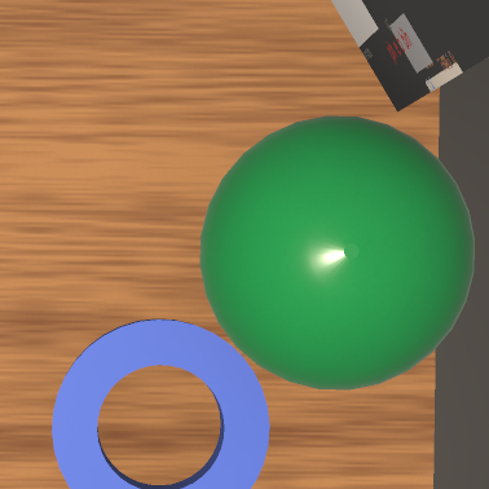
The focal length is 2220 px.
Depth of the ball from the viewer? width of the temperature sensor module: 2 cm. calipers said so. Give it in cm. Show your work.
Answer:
Real span: about 6.5 cm
Opposite edges: (201, 253), (474, 253)
Span in the image = 474 - 201 = 273 px
Depth = focal length * real span / span in the image = 2220 * 6.5 / 273 = 52.9 cm
